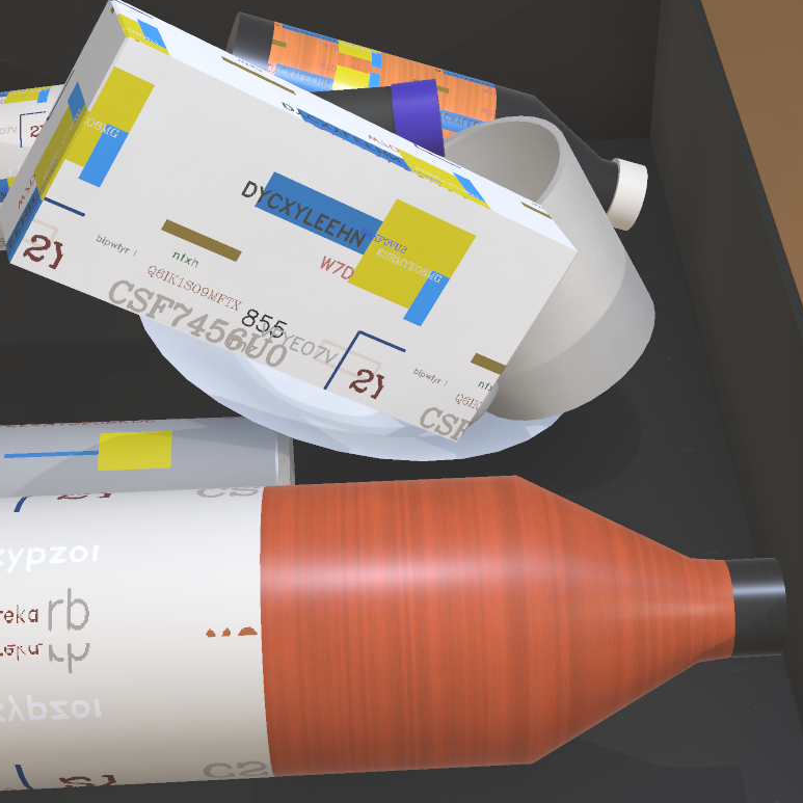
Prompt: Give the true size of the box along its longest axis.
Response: 17.3 cm.

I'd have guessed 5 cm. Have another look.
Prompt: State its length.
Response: 17.3 cm.

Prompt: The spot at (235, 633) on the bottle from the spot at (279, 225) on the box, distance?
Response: 13.7 cm.

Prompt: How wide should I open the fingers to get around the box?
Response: 8.6 cm.

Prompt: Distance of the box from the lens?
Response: 59.2 cm.

